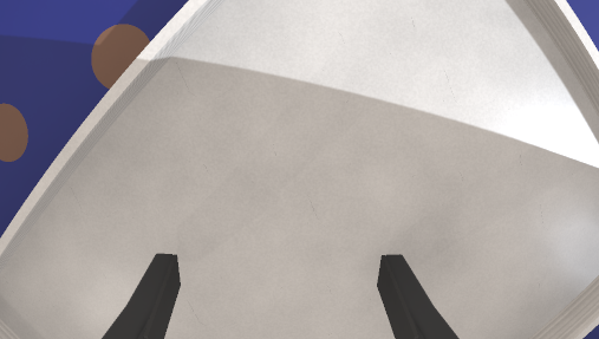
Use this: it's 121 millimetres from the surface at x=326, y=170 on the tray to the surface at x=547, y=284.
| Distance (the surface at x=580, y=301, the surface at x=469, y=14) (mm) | 145 |
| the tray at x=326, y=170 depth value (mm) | 164 |
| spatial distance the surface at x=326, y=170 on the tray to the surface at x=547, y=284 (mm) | 121 |
